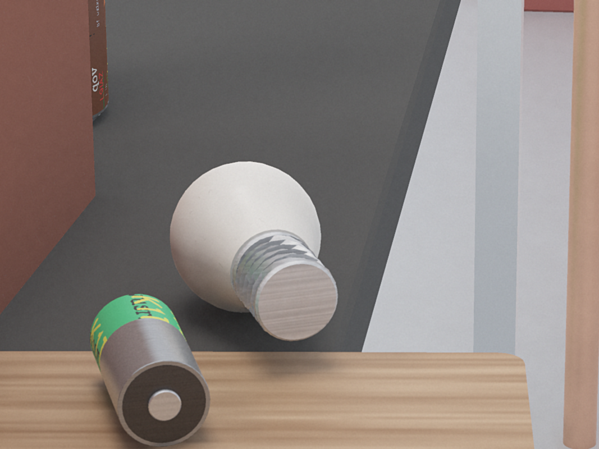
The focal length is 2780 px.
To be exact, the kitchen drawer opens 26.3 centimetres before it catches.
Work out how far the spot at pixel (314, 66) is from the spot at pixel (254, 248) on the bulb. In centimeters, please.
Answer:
28.9 centimetres
